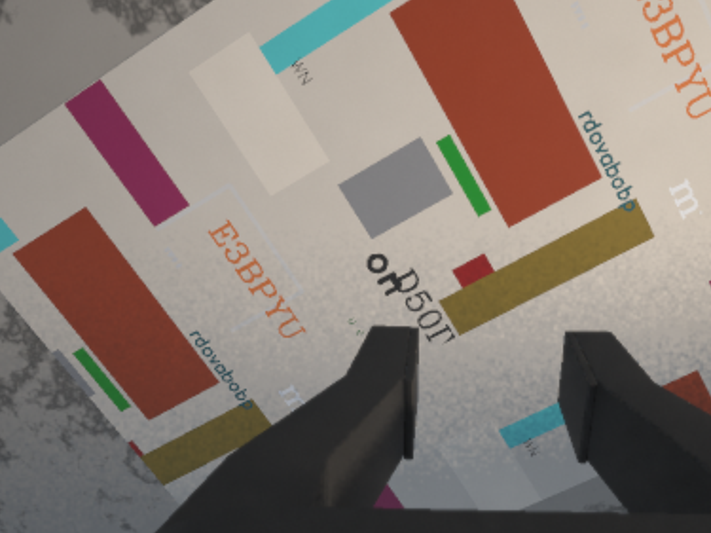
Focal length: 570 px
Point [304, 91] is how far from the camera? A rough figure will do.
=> Approximately 19 cm
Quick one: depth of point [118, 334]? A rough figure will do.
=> Approximately 23 cm
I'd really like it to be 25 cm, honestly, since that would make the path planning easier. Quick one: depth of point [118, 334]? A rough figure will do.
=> Approximately 23 cm
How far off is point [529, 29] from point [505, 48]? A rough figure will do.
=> Approximately 1 cm
